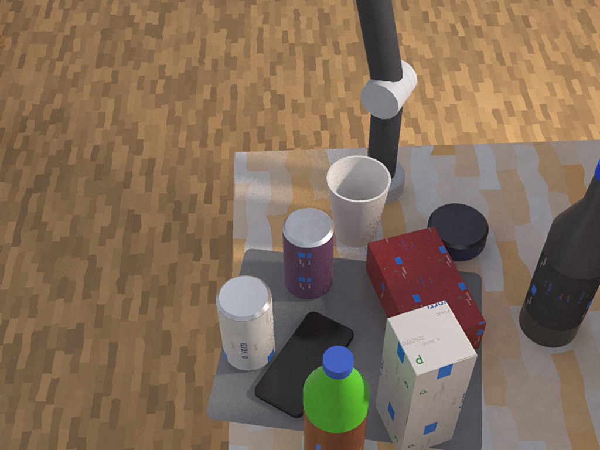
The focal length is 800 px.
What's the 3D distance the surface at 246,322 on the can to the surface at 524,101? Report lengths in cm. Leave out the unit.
169.6
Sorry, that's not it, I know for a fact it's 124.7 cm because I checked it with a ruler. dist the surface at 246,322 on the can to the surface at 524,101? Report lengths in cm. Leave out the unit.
124.7
